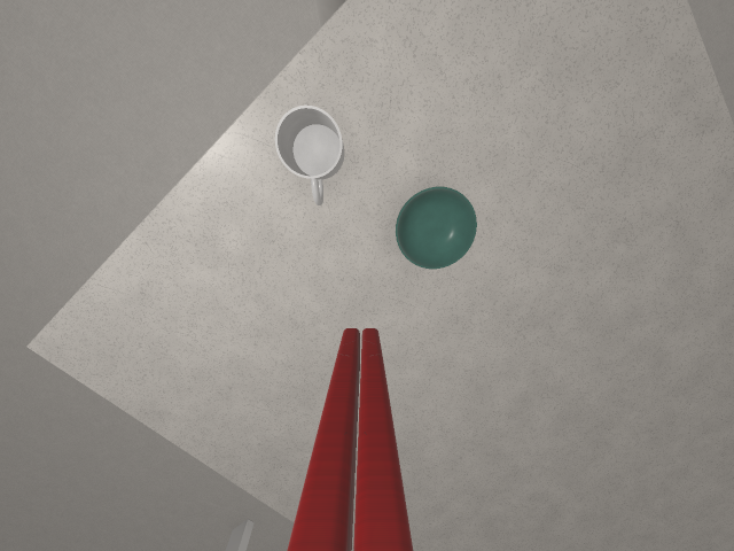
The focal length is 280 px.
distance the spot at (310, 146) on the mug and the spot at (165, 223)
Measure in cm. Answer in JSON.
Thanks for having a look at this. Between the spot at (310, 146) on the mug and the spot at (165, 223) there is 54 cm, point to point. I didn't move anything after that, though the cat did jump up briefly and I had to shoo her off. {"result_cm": 54}
